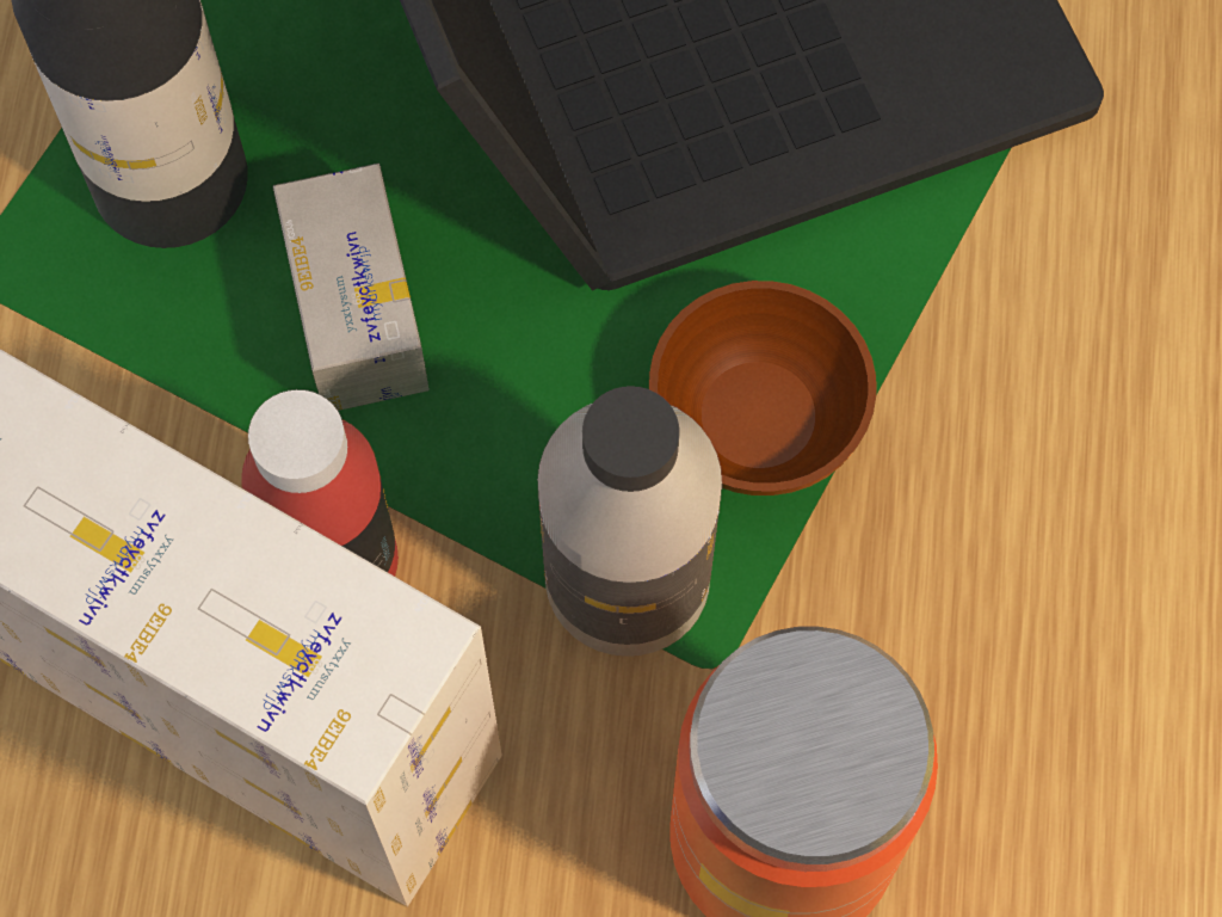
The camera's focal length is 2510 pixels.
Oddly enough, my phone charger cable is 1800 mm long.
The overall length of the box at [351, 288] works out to 84 mm.
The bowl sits 928 mm from the camera.
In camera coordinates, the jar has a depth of 742 mm.
